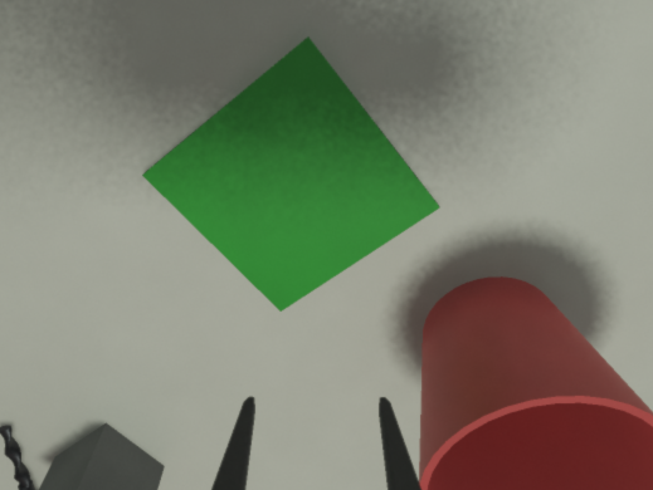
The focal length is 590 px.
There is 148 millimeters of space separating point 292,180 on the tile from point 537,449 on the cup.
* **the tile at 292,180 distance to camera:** 224 millimeters
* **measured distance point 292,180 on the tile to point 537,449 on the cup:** 148 millimeters
